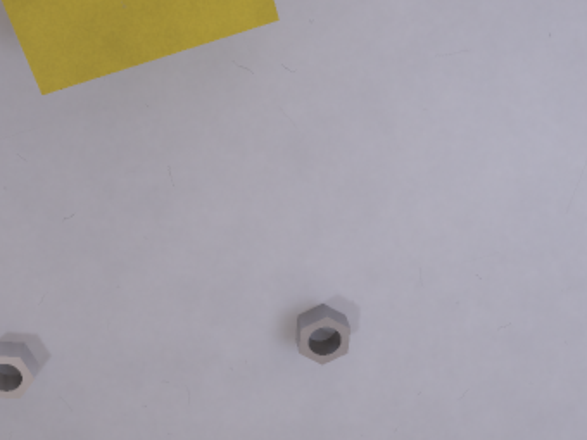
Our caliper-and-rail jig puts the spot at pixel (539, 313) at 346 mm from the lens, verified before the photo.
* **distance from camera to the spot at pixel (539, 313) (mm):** 346
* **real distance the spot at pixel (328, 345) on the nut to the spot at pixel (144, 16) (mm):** 166
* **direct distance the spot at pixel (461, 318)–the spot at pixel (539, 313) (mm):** 34
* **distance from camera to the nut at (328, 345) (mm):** 333
